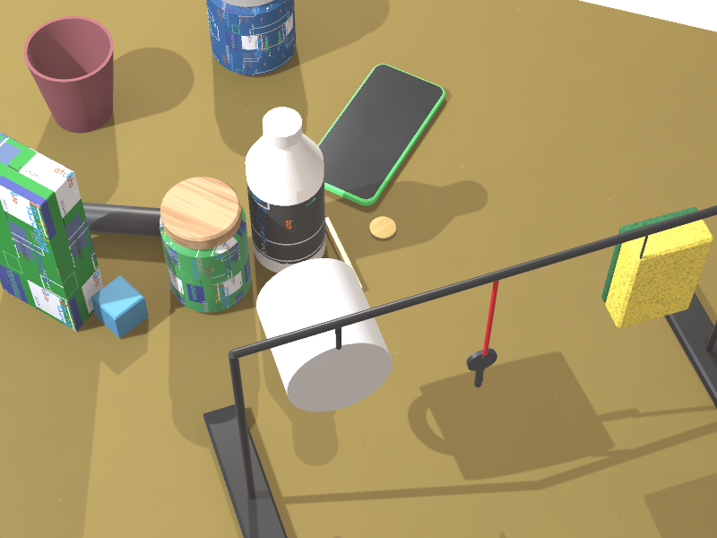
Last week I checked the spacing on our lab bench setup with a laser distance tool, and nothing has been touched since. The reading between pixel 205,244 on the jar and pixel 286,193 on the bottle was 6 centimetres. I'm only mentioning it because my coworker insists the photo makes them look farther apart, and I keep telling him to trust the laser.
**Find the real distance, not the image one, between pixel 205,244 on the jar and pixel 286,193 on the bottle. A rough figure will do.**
6 centimetres.

